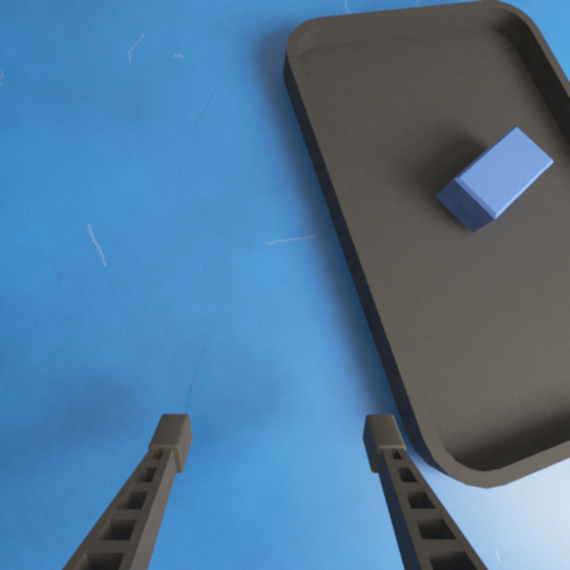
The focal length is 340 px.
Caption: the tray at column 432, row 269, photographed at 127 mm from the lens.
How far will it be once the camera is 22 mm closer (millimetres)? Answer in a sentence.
Going by the figure you gave, it's 105 mm.
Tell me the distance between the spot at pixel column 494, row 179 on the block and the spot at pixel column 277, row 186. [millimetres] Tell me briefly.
79 mm
